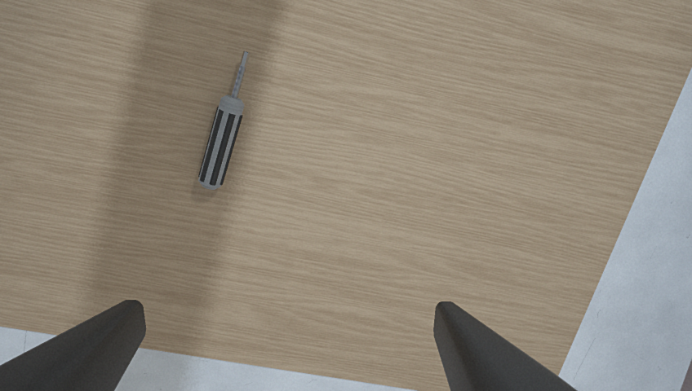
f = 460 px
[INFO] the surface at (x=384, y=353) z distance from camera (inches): 16.1
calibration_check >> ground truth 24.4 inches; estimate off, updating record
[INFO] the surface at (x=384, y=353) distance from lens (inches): 24.4
